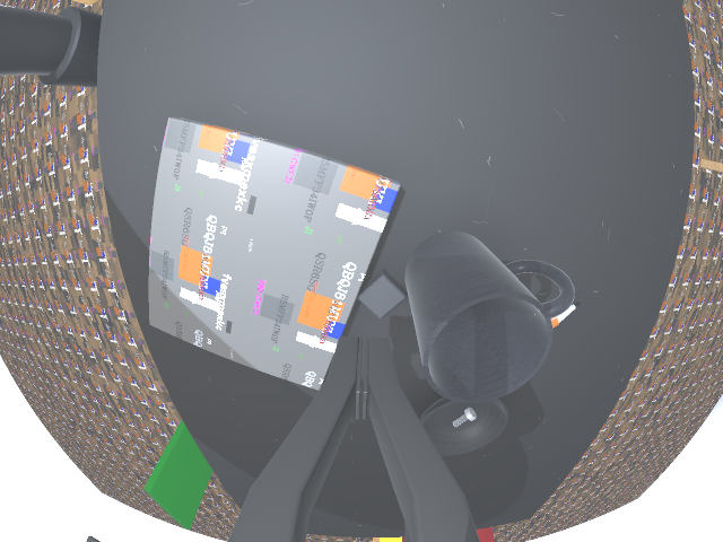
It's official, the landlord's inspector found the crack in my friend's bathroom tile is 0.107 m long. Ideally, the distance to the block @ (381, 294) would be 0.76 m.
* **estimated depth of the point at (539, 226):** 0.228 m.
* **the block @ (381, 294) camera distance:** 0.24 m.
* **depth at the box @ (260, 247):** 0.22 m.
